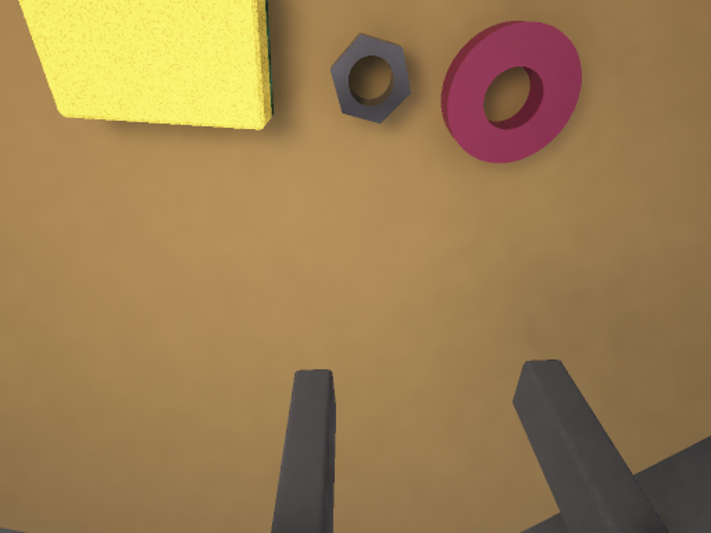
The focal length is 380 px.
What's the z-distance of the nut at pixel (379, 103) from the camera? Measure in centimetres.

about 20.6 centimeters

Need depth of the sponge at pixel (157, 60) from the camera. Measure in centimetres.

about 18.3 centimeters

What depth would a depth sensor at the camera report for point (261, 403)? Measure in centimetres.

about 38.4 centimeters

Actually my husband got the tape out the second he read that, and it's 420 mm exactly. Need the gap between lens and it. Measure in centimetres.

42 centimeters

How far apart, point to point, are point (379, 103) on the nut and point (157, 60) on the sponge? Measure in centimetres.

about 12.4 centimeters

